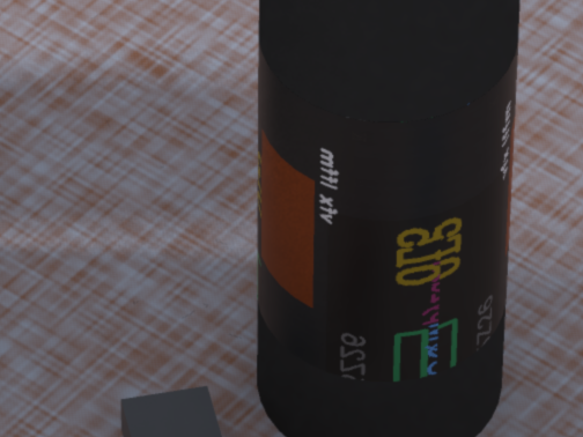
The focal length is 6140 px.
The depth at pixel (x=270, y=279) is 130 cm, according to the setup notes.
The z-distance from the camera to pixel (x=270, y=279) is 130 cm.
